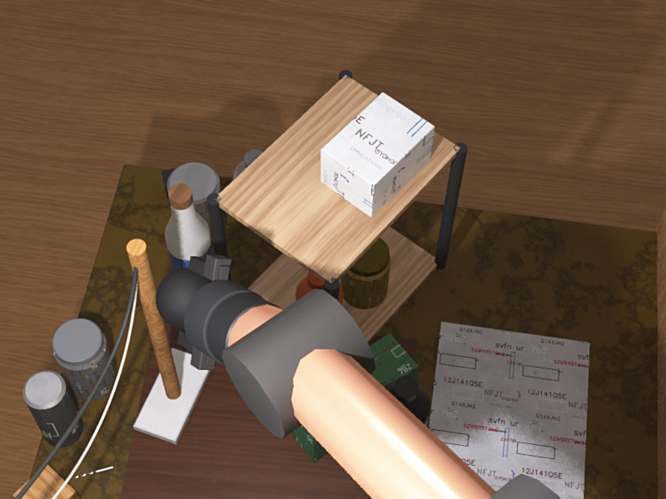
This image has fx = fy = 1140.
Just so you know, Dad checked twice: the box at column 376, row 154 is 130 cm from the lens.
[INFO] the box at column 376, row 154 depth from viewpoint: 130 cm
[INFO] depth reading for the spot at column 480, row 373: 154 cm
